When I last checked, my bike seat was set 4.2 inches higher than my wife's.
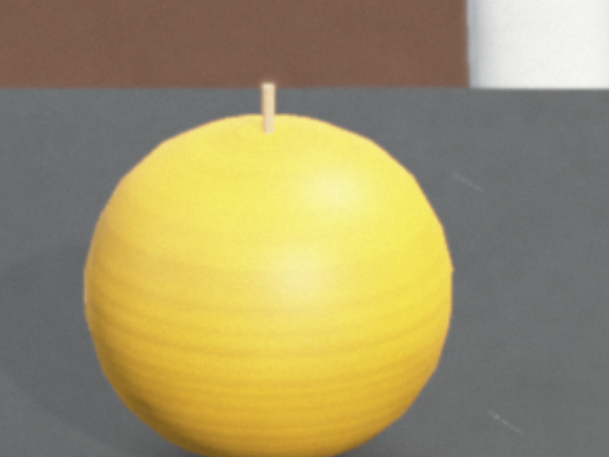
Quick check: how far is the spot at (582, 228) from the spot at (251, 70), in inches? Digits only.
123.5

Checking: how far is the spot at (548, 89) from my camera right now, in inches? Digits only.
44

